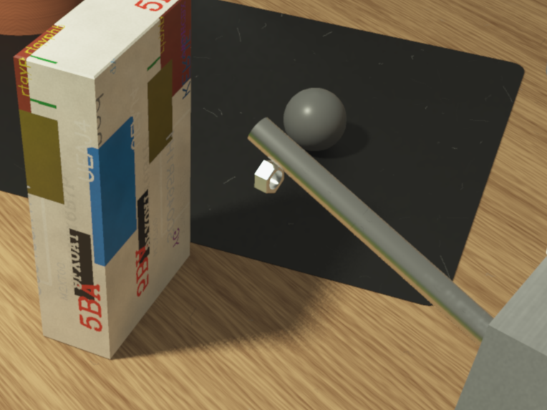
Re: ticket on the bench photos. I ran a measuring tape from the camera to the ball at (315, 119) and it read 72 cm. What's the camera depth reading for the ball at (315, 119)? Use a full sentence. The ball at (315, 119) sits 72 cm from the camera.
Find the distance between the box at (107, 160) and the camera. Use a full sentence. The camera is separated from the box at (107, 160) by 51.5 cm.
